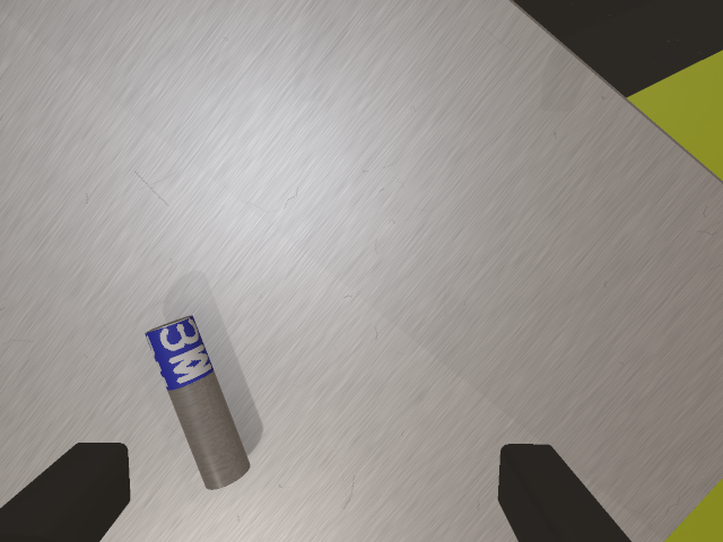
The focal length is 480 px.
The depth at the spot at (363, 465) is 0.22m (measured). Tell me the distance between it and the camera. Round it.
0.22m
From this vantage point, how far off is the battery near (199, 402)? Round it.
0.2m
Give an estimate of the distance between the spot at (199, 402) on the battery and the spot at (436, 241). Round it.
0.12m
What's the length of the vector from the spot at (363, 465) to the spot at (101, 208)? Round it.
0.17m
